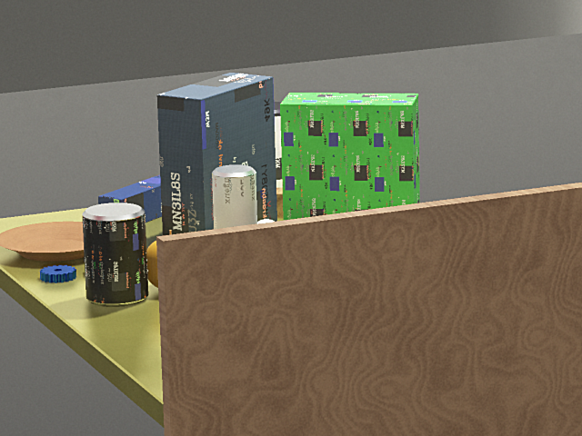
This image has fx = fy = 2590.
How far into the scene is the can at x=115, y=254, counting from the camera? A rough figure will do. 3 metres
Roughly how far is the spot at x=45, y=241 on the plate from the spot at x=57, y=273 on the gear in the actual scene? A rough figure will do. 0.2 metres
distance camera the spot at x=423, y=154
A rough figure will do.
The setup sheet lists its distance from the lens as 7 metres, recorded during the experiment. 7 metres
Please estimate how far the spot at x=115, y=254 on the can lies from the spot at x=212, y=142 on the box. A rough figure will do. 0.3 metres
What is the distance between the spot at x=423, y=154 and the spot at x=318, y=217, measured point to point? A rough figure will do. 4.3 metres
